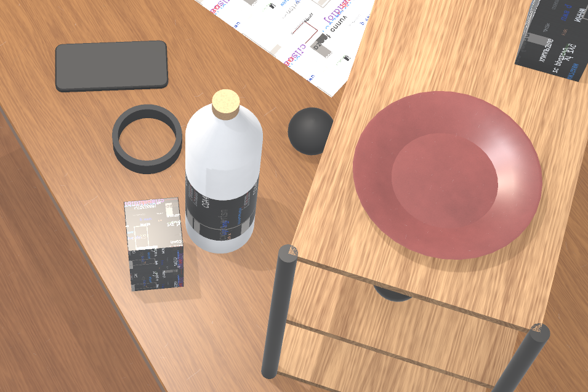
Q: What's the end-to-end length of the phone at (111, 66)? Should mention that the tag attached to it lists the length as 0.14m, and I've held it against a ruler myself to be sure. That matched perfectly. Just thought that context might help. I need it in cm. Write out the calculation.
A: Physical size ≈ 14.0 cm (from the question)
No estimate is needed, so the answer is 14.0 cm.
